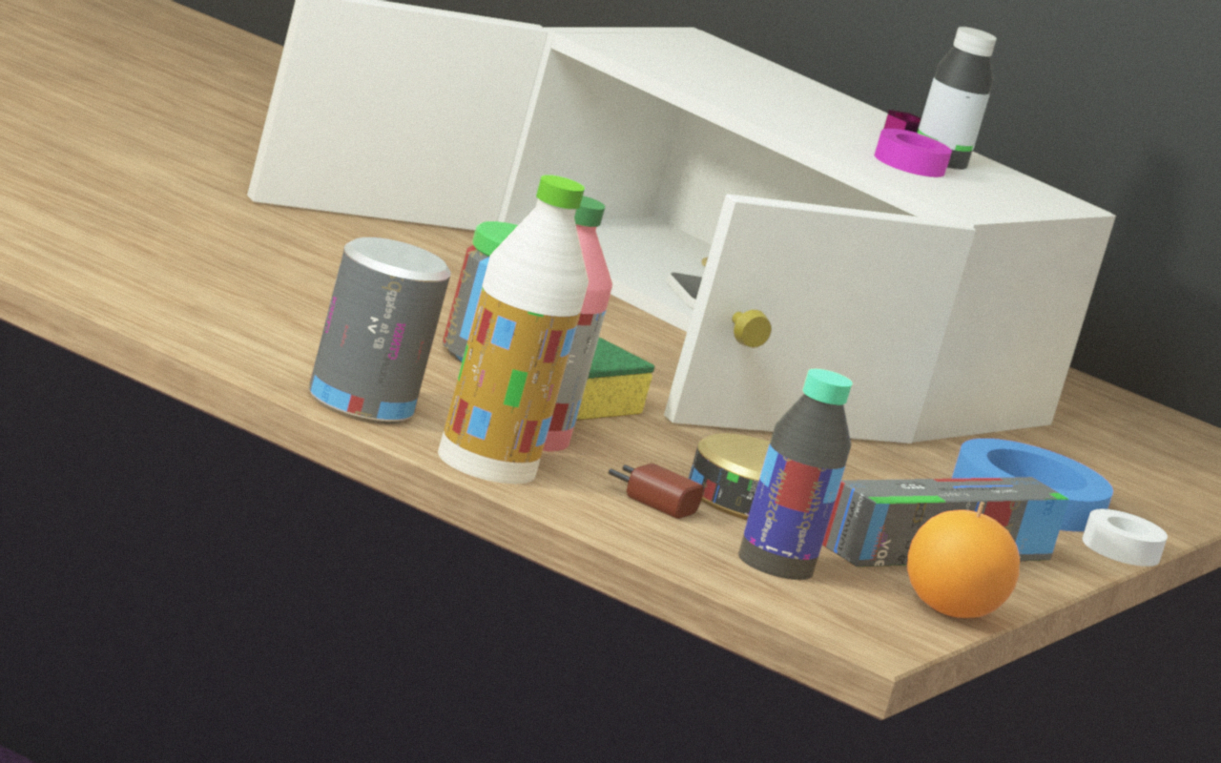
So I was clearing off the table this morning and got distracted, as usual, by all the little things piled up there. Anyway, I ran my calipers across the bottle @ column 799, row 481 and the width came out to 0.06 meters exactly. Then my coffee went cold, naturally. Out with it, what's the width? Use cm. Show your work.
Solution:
Actual span = 6.0 cm (from the question)
No estimate is needed, so the answer is 6.0 cm.
